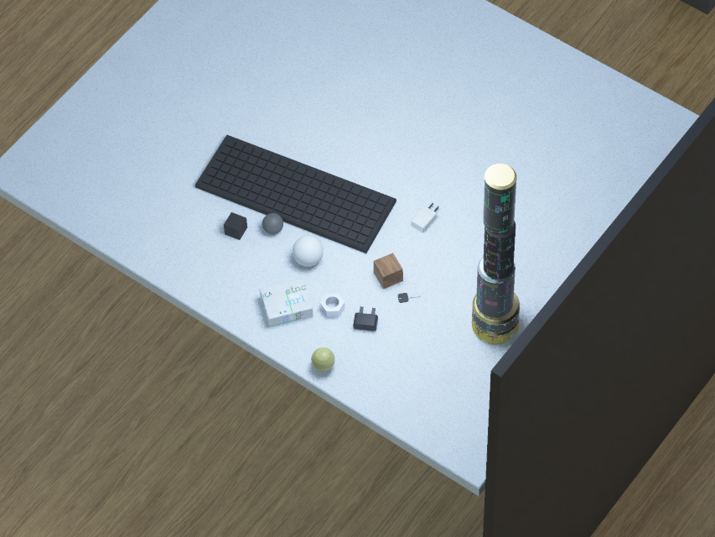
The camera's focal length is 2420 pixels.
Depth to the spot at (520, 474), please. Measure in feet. About 13.9 feet.
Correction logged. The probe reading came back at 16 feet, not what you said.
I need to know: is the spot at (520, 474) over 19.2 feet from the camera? No.
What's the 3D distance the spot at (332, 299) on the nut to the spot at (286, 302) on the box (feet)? About 0.3 feet.
